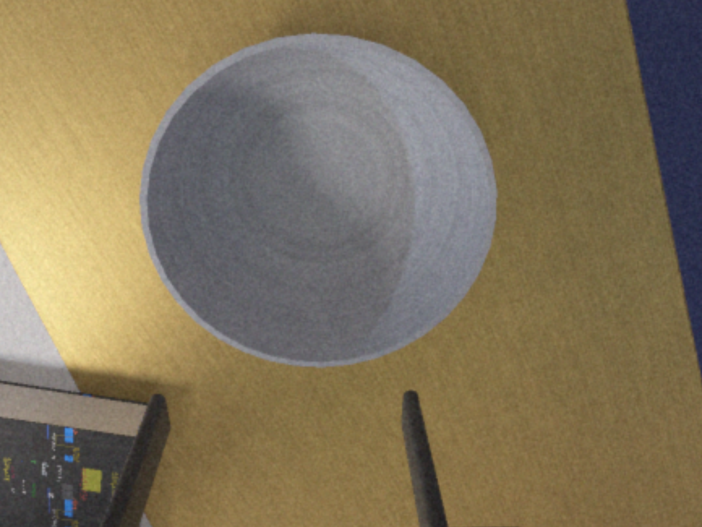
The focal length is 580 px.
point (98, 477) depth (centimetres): 34.7
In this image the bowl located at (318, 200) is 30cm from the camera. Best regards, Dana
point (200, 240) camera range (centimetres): 27.8
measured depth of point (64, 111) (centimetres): 27.7
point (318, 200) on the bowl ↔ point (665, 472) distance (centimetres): 31.1
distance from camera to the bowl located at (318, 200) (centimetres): 30
